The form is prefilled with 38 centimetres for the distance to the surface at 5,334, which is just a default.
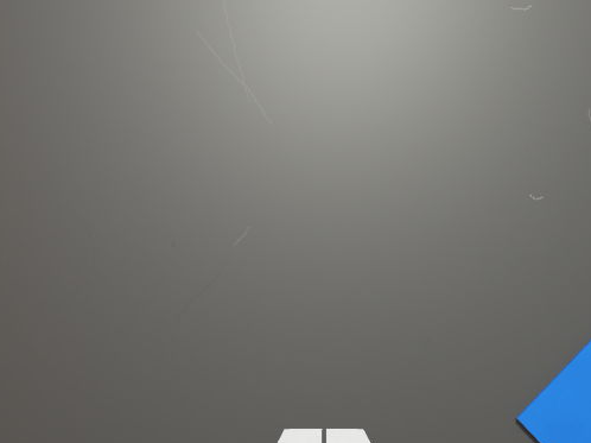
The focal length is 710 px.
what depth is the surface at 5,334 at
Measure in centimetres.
28.8 centimetres
